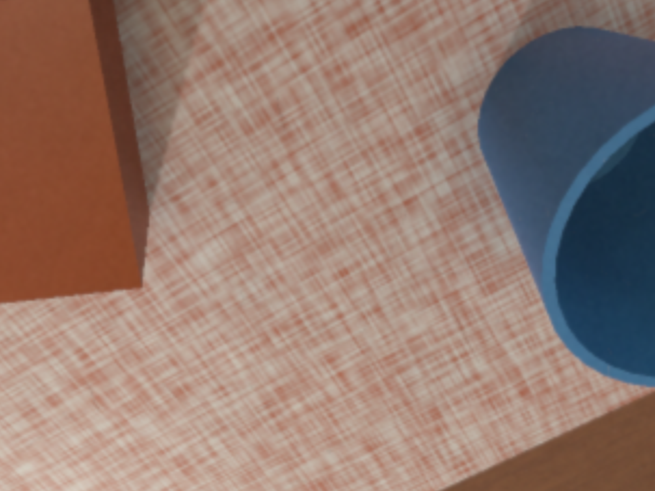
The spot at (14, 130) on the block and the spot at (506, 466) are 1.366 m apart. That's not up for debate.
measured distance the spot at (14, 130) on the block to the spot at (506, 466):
1.366 m
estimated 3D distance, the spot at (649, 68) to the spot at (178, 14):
0.128 m
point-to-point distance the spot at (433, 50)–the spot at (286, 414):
0.141 m
